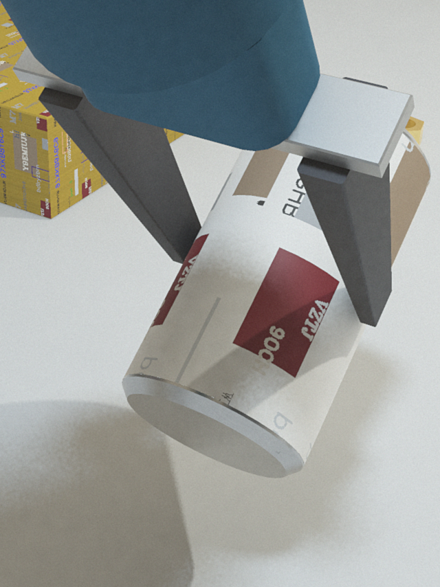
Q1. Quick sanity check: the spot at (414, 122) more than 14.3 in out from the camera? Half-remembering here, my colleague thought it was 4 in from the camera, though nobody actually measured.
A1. yes

